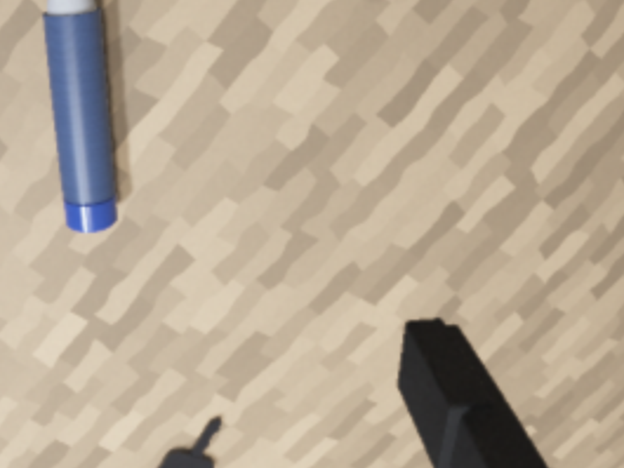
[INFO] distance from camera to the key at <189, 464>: 309 mm
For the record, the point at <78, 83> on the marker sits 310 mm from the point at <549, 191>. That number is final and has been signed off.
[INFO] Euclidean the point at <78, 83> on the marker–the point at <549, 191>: 310 mm
